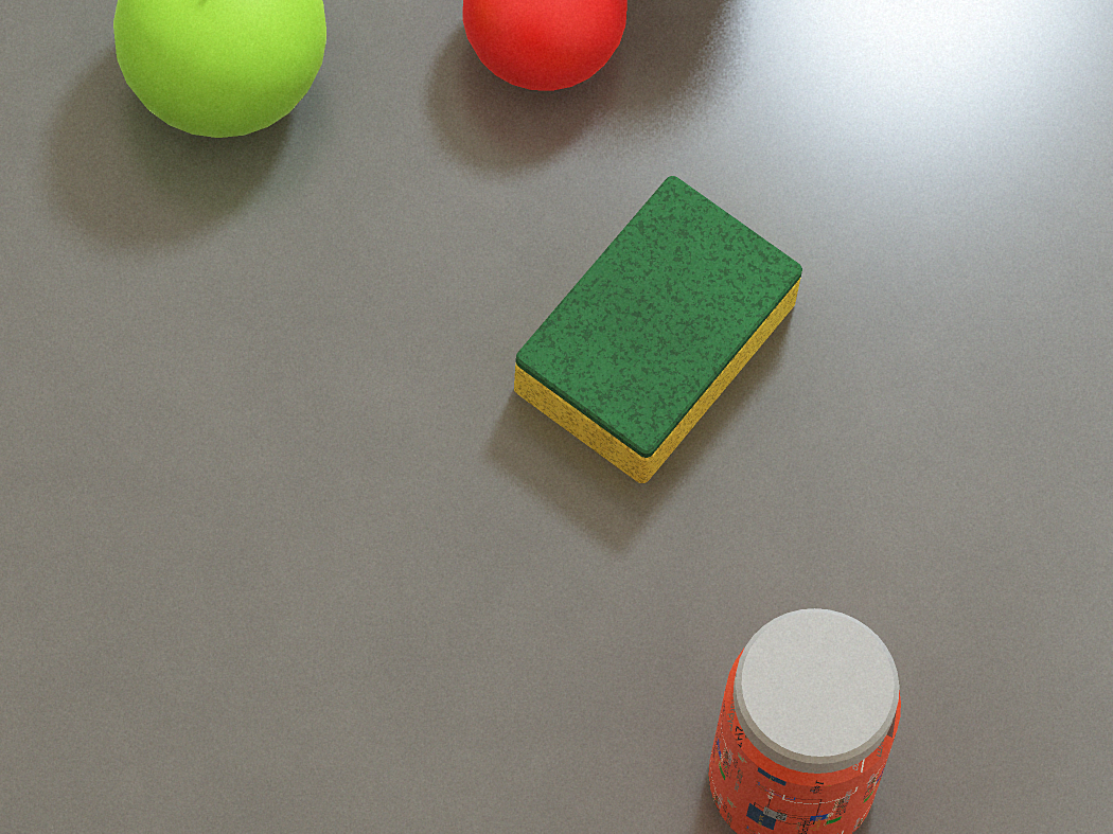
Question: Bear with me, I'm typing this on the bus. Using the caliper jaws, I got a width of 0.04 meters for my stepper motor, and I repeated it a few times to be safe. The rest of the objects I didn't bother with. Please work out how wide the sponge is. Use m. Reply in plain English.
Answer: Probably around 0.07 meters.

